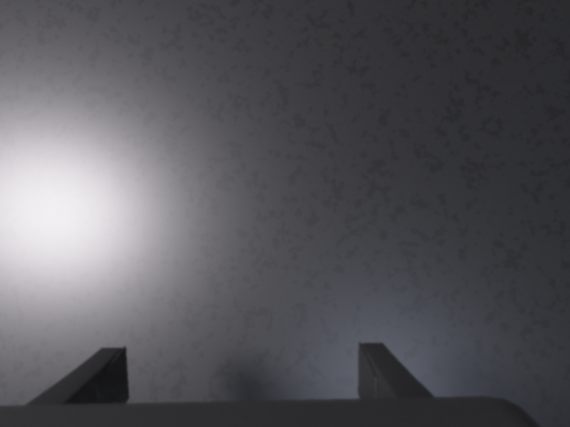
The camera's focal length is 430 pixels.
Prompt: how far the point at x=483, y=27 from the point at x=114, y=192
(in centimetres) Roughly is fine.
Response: about 19cm

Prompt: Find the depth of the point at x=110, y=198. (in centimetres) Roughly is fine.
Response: about 19cm

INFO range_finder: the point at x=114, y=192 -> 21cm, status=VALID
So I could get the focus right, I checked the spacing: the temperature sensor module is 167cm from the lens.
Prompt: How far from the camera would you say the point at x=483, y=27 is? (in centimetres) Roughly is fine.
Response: about 22cm

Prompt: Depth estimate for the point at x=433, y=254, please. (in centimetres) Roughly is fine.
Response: about 21cm

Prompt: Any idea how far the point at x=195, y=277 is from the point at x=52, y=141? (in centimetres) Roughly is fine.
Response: about 10cm

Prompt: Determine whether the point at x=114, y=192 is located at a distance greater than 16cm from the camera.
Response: yes

